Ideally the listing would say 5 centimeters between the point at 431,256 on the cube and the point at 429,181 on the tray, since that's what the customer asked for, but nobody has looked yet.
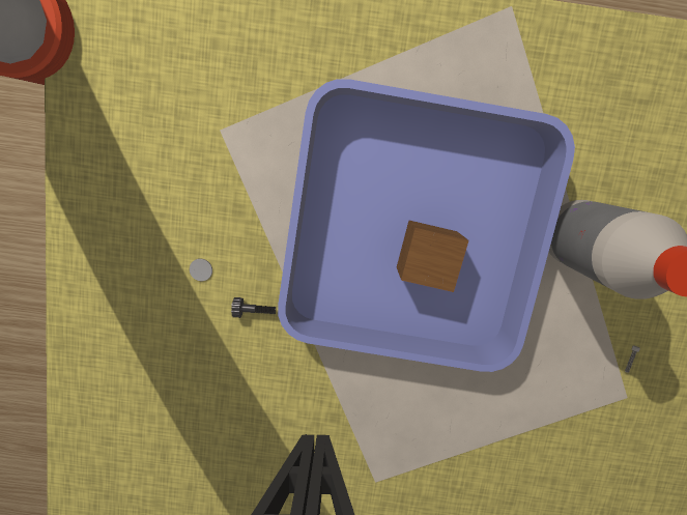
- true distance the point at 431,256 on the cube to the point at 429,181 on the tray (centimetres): 7
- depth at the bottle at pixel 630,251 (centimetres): 31
